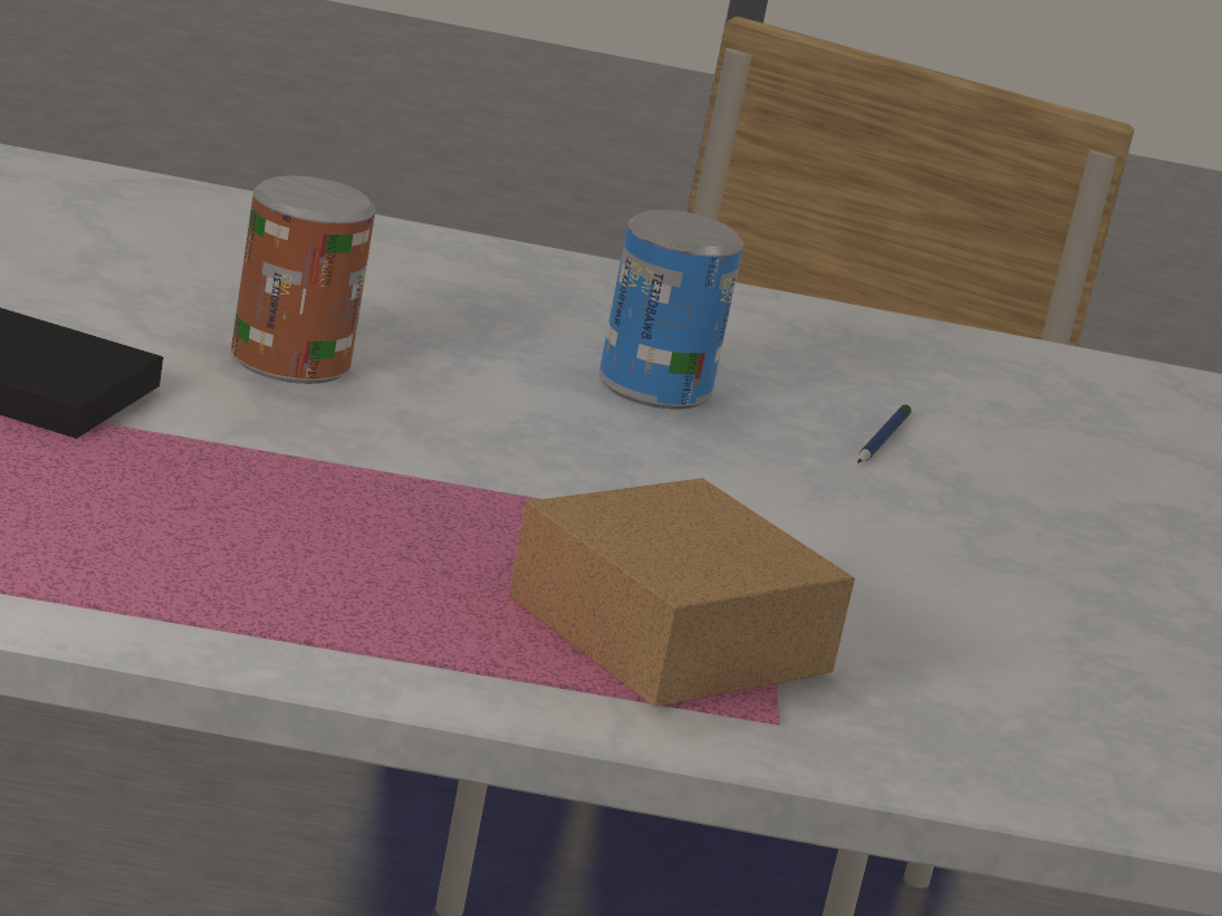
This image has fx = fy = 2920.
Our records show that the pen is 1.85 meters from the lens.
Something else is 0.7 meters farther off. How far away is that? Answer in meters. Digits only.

2.55

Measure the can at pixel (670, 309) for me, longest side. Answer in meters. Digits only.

0.12

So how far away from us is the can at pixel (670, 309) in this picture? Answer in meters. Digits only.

1.81

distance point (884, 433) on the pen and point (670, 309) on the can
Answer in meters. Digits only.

0.16

